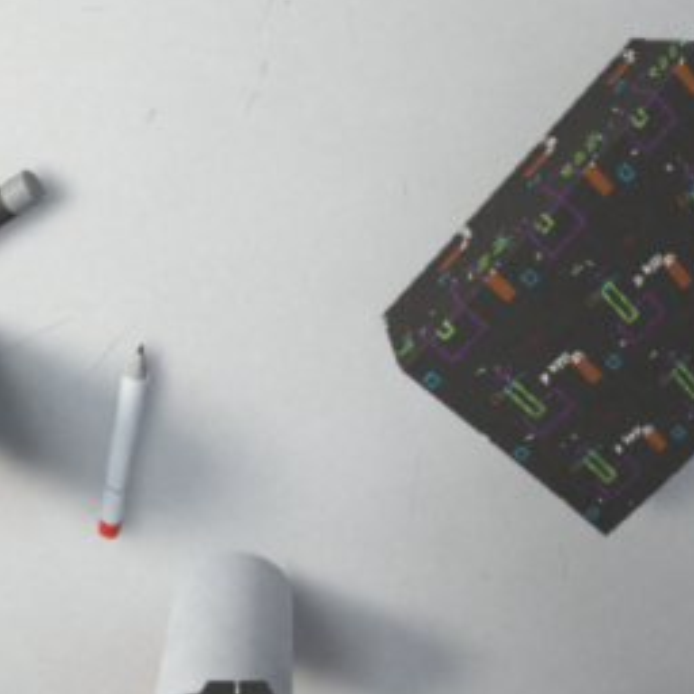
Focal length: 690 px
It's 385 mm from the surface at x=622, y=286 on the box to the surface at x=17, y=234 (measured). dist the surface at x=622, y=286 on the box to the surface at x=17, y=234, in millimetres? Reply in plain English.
It's 385 mm, as stated.
